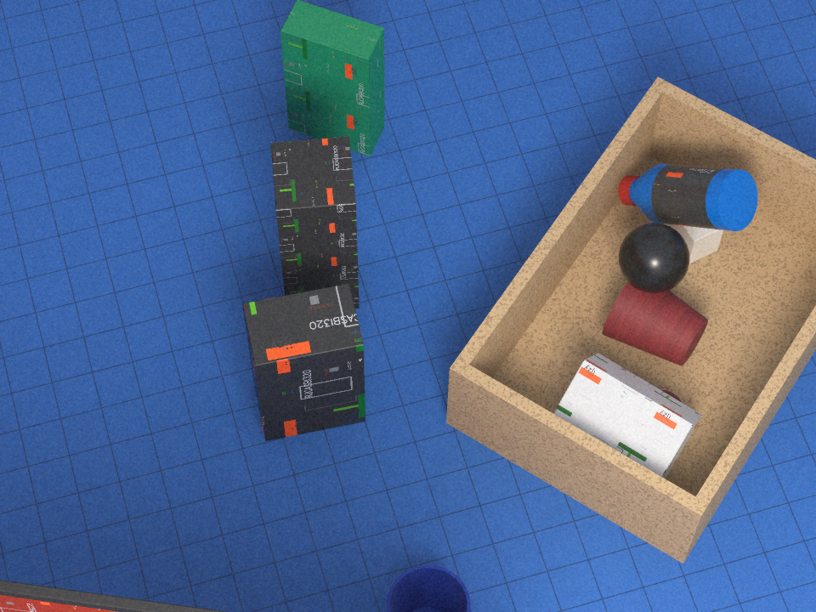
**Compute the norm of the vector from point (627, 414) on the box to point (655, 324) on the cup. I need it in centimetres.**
12 centimetres

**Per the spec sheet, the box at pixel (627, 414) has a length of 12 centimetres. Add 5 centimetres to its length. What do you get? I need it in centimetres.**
17 centimetres

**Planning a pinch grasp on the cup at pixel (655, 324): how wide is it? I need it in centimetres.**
9 centimetres

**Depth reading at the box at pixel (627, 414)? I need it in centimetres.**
181 centimetres

